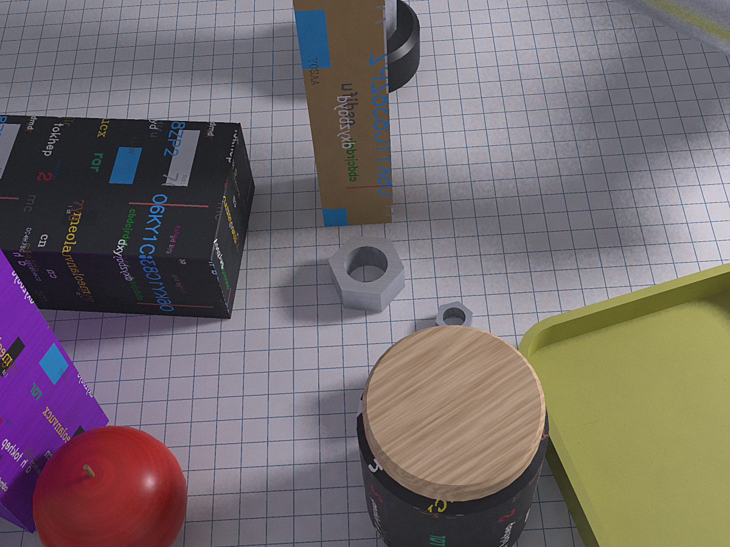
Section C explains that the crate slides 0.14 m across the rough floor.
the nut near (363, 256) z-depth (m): 0.581
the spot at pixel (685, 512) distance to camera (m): 0.495
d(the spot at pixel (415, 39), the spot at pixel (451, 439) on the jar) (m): 0.326
